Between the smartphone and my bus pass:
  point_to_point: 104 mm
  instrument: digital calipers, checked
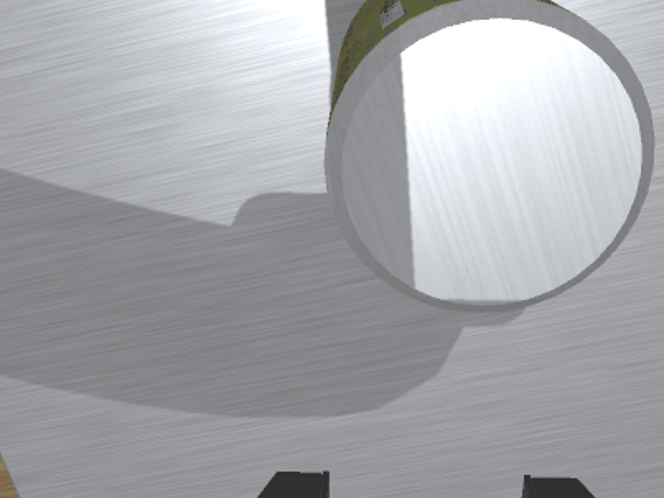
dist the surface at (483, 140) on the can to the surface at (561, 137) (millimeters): 17
